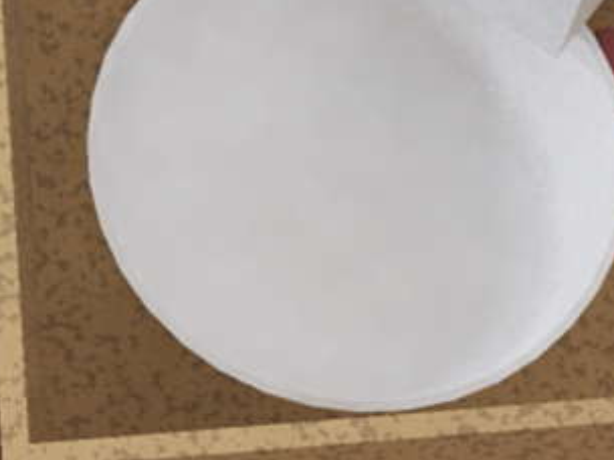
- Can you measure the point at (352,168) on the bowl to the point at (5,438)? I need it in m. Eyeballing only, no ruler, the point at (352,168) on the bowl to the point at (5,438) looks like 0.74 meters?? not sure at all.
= 0.17
